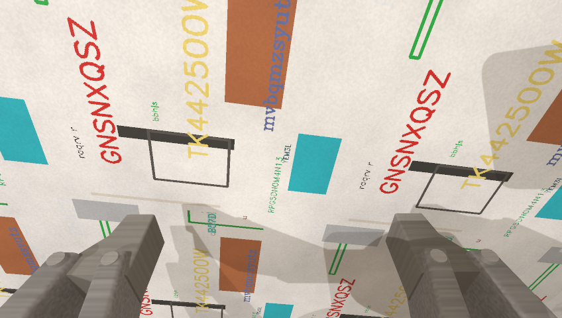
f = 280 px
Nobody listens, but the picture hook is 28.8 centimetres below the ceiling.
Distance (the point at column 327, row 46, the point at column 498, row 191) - 9 centimetres
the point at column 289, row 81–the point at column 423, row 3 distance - 4.1 centimetres
